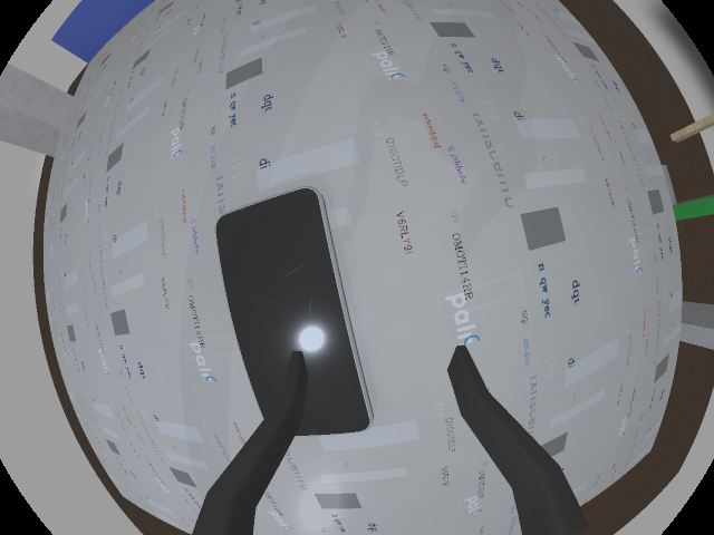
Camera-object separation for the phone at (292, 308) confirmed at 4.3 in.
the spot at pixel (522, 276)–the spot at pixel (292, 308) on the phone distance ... 4.4 in
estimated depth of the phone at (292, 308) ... 4.3 in
